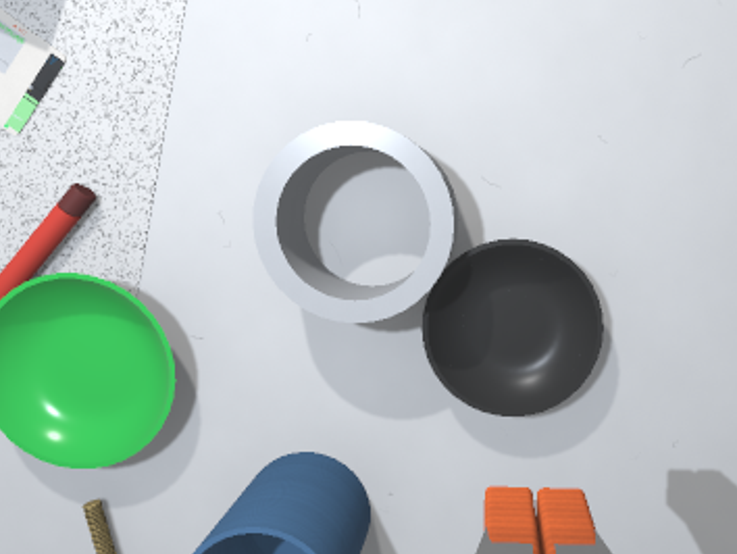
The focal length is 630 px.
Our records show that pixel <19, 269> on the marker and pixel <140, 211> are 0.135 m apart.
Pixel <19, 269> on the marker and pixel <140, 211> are 0.135 m apart.
